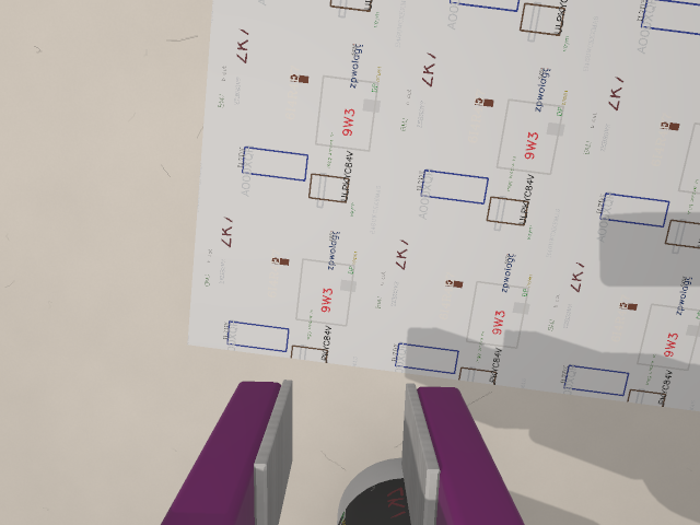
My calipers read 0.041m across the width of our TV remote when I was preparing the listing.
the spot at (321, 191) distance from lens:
0.188m
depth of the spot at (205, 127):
0.185m
